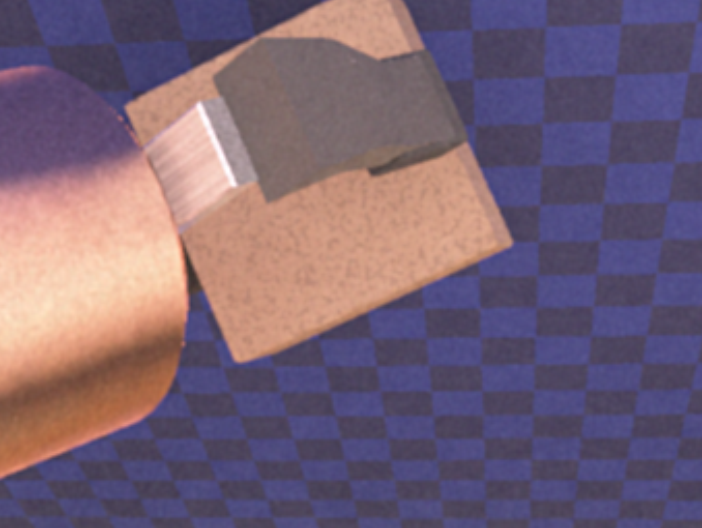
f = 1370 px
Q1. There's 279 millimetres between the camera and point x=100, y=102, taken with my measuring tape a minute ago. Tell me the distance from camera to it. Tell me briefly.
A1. 279 millimetres.

